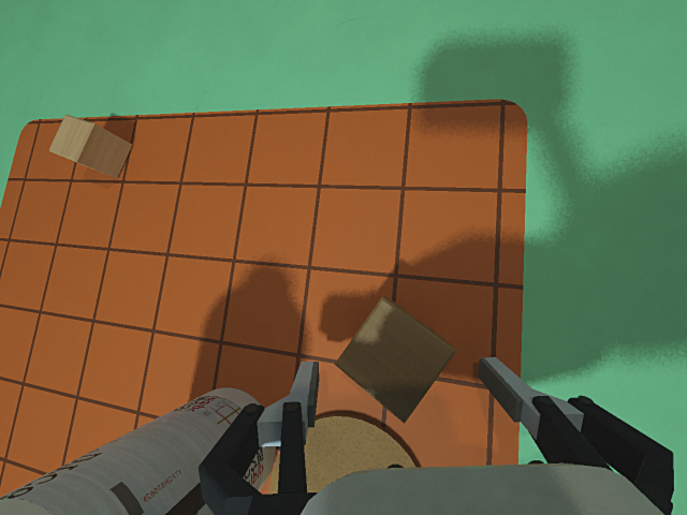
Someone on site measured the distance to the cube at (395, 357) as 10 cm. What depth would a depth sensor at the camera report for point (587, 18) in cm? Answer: Roughly 13.5 cm
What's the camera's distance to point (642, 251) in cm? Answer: Roughly 11.7 cm
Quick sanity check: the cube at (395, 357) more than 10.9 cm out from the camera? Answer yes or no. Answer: No
